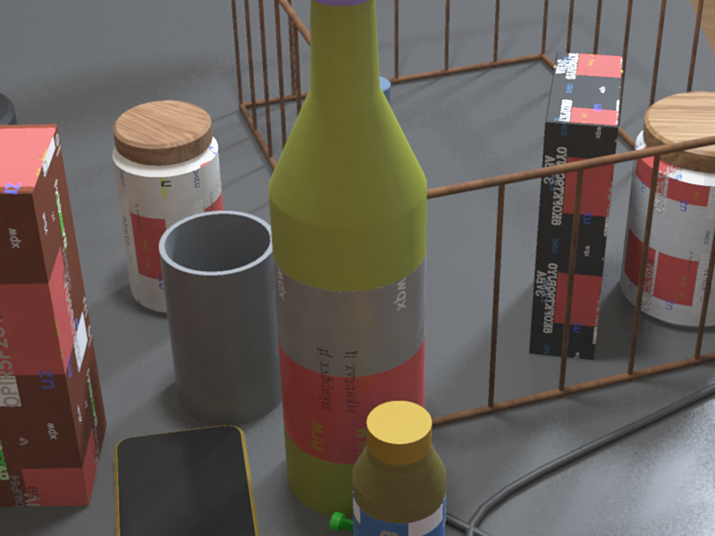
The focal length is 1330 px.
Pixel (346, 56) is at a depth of 58 centimeters.
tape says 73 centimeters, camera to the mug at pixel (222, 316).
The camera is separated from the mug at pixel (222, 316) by 73 centimeters.
